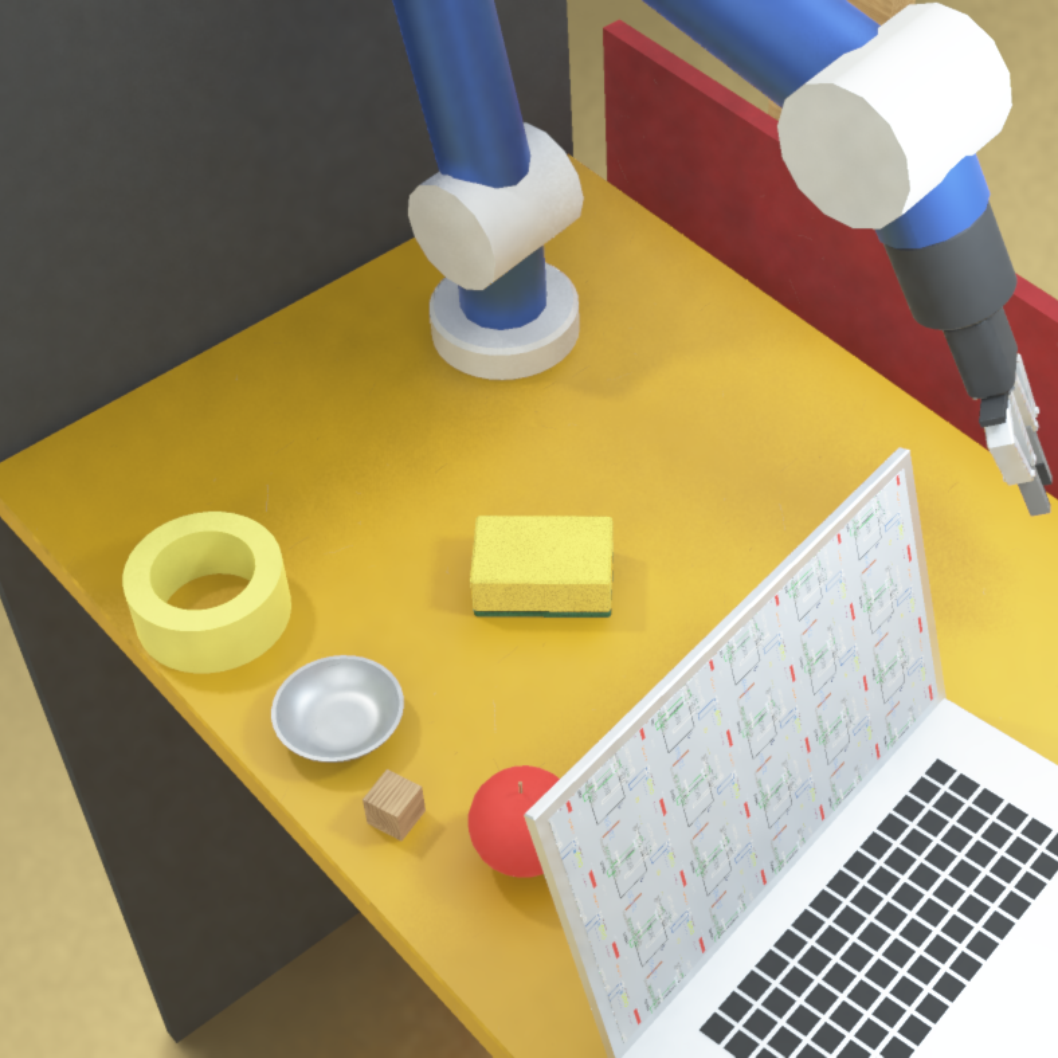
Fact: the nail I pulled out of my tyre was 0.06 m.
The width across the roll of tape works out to 0.11 m.
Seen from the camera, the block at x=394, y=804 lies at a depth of 1.33 m.
